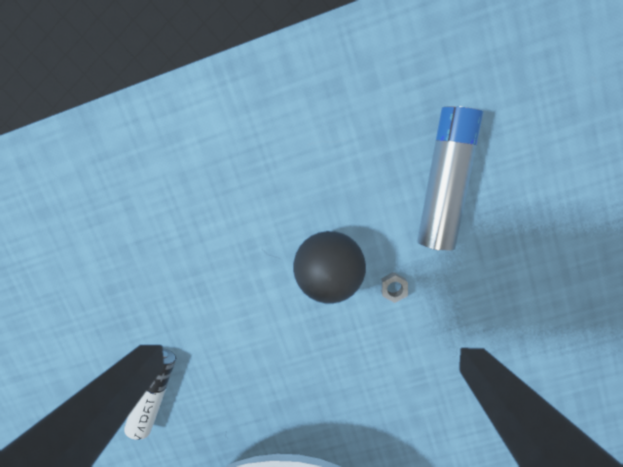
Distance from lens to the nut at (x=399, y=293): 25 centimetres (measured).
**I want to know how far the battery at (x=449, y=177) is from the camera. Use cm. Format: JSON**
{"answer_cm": 21.8}

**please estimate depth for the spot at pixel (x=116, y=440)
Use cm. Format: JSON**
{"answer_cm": 28.6}

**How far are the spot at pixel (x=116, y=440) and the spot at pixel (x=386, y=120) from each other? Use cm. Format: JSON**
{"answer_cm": 27.9}

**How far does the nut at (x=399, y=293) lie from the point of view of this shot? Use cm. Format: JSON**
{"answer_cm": 25}

